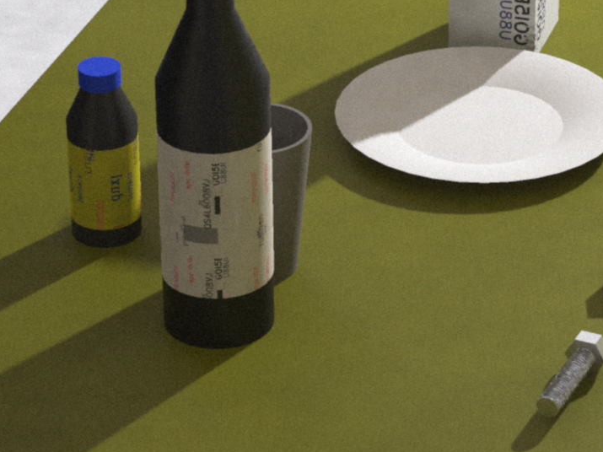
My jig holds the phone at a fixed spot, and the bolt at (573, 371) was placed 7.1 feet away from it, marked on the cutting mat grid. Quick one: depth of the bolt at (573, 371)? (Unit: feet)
7.1
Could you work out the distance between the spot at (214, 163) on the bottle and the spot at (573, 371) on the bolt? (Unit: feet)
0.9
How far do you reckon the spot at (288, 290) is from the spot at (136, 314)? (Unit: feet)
0.4
